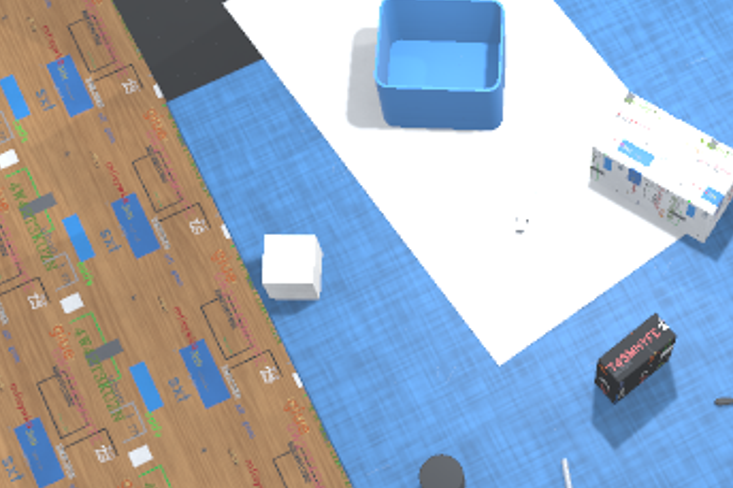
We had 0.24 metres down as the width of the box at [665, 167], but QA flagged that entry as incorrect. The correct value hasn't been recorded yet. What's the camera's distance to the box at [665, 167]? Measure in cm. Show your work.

Physical size ≈ 9.0 cm
Edge pixels: (642, 208), (688, 126)
Size in the image = √((688 − 642)² + (208 − 126)²) = 94 px
Focal length ≈ 1480 px
Depth = focal length × physical size / size in the image = 1480 × 9.0 / 94 = 141.7 cm
